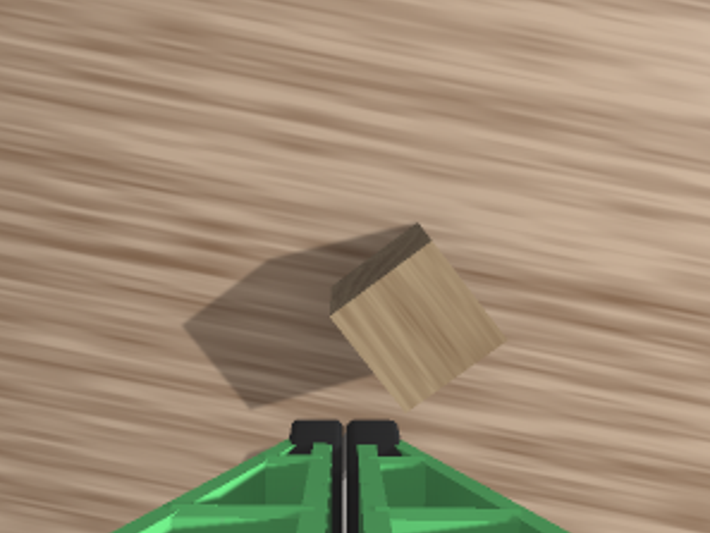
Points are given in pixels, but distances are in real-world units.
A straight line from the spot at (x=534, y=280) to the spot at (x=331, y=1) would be 12.8 cm long.
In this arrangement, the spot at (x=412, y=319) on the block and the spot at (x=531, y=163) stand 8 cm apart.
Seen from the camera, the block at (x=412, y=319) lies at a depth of 22.7 cm.
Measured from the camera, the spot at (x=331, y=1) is 24.4 cm away.
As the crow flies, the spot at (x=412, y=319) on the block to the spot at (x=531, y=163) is 8 cm.
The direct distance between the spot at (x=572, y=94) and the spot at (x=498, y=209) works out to 5 cm.
